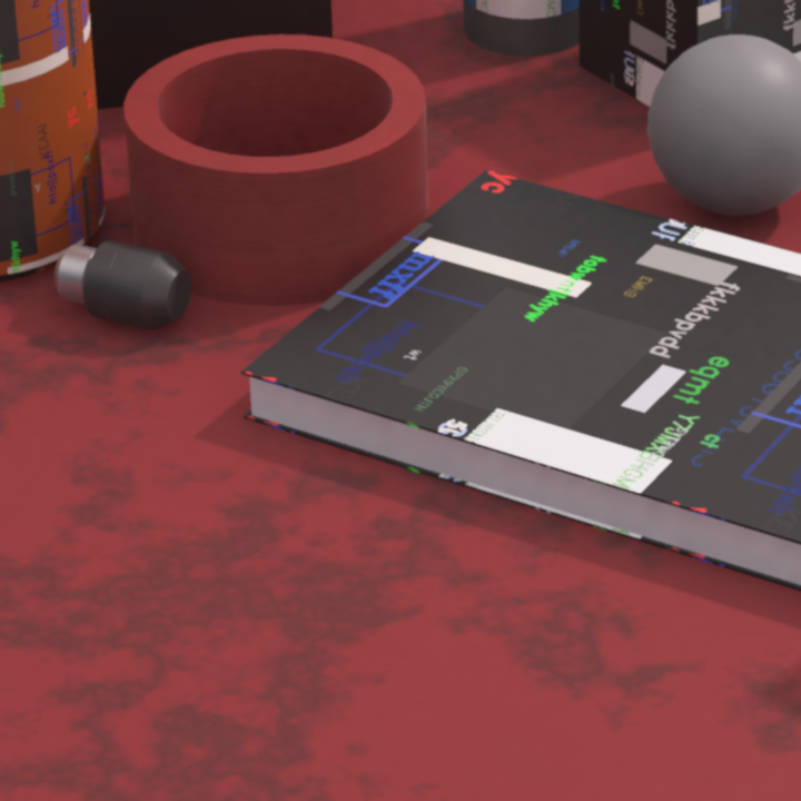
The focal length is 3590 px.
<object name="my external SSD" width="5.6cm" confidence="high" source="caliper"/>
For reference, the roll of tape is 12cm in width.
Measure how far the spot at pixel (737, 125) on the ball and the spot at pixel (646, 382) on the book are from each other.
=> 15.2cm
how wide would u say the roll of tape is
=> 12cm
